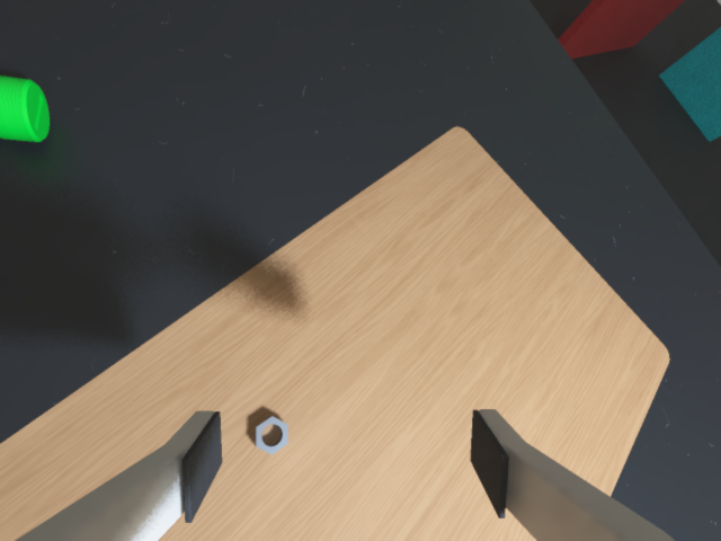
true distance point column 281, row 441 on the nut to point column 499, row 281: 0.23 m
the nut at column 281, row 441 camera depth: 0.24 m
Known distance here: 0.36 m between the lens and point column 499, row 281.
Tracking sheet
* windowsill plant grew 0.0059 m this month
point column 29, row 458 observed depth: 0.21 m
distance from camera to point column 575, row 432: 0.33 m
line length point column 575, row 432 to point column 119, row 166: 0.42 m
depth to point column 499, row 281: 0.36 m
